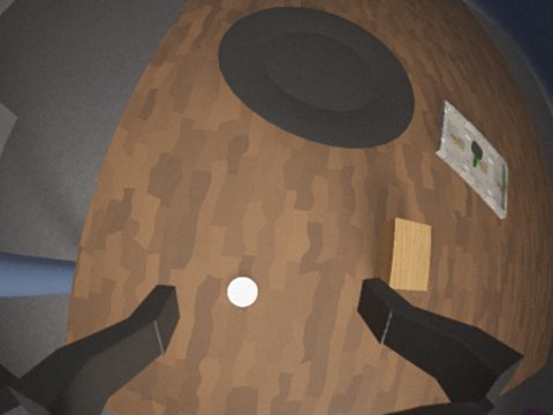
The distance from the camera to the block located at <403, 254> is 20.2 cm.
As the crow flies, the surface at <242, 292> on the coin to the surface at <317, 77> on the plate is 25.6 cm.
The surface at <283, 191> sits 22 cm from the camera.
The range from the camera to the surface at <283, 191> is 22 cm.
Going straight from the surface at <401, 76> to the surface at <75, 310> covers 46.9 cm.
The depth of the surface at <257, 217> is 21.1 cm.
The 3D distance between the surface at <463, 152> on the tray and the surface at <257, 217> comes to 30.4 cm.
